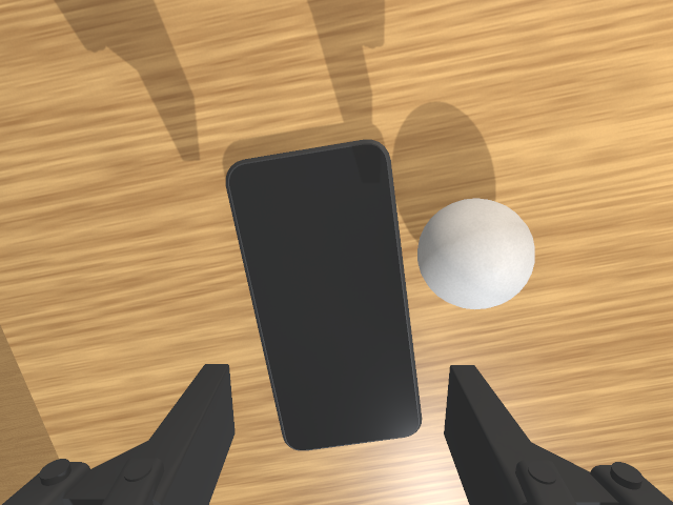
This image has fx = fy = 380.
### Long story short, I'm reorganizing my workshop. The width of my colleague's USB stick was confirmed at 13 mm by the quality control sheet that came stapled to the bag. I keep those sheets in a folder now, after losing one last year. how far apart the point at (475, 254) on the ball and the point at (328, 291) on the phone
The distance is about 65 mm.

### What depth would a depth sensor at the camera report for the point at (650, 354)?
182 mm.

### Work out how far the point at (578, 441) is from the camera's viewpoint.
Looks like 194 mm.

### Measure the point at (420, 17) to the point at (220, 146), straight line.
Around 94 mm.

